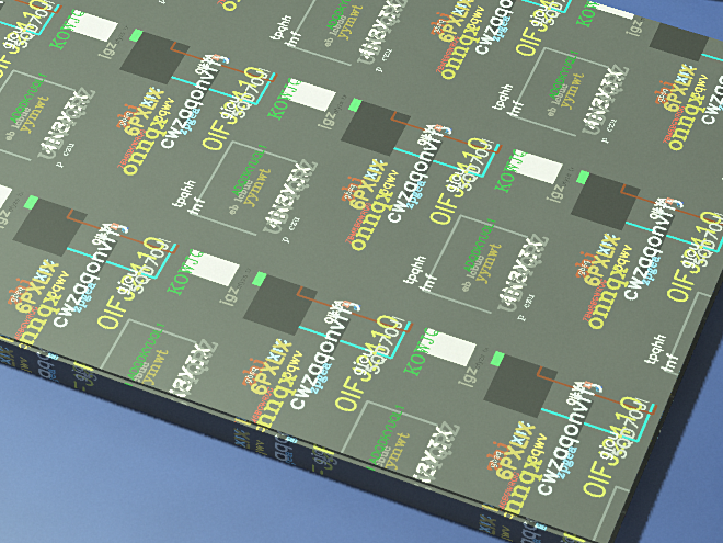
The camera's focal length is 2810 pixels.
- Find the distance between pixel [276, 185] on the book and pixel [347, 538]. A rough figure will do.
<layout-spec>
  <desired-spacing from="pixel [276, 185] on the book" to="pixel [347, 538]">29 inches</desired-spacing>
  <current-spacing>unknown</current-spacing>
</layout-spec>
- Around 4 inches, point to point.
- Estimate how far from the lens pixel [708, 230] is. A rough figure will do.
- Close to 27 inches.
